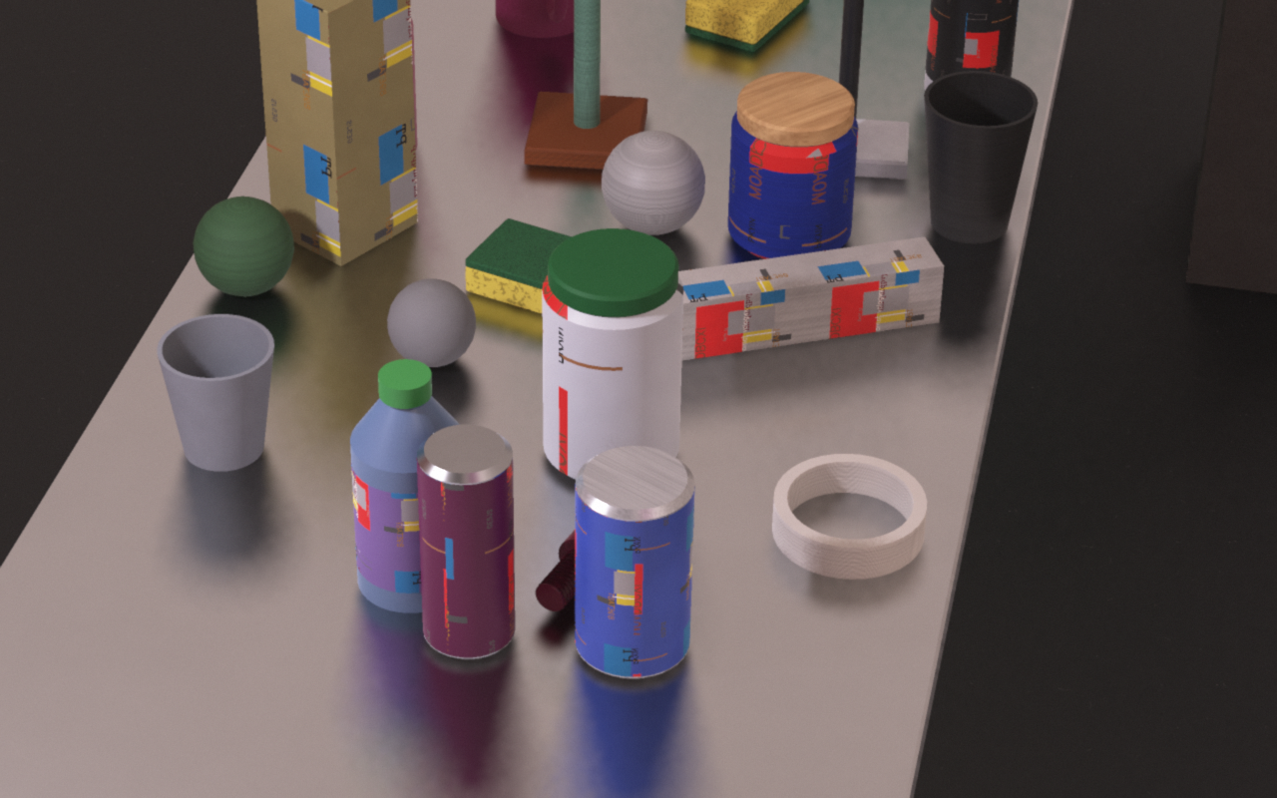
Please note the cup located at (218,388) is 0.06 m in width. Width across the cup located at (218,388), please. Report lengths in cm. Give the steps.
Physical size = 6.0 cm, as given
No estimate is needed, so the answer is 6.0 cm.
